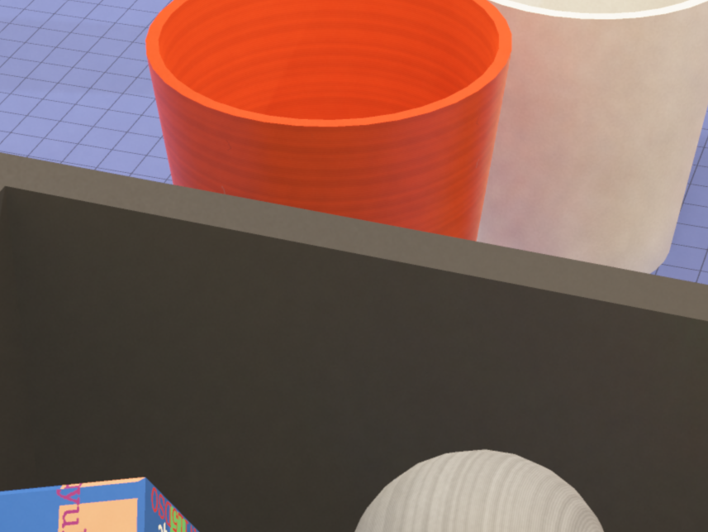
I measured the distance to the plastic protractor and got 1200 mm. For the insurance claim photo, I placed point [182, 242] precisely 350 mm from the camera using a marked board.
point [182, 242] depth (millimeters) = 350
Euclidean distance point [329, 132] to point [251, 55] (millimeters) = 72
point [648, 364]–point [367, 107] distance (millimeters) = 169
